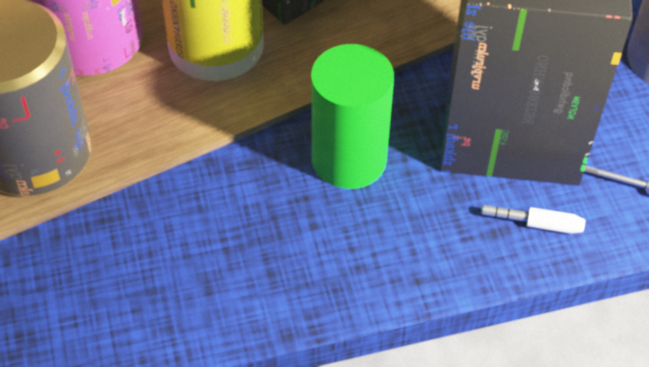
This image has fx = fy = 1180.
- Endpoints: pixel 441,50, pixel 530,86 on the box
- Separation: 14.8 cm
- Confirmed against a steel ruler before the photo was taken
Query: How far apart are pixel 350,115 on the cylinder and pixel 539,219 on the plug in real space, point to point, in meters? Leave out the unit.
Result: 0.14
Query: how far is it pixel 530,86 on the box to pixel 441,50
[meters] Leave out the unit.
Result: 0.148
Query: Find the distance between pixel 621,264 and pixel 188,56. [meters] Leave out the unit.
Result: 0.315
